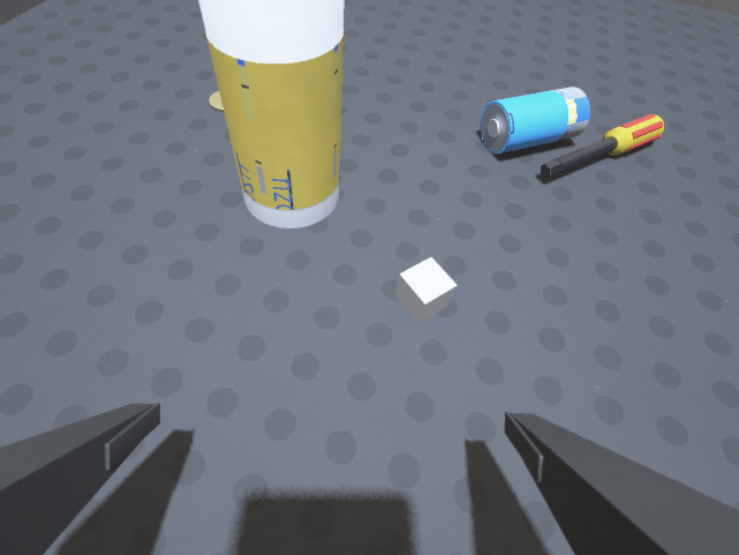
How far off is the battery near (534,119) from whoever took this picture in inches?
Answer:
10.4in.
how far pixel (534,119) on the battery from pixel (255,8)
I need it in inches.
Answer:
7.3in.
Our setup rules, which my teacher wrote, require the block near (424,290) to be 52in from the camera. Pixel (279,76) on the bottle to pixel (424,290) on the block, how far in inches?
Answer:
4.3in.
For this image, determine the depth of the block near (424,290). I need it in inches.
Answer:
7.7in.
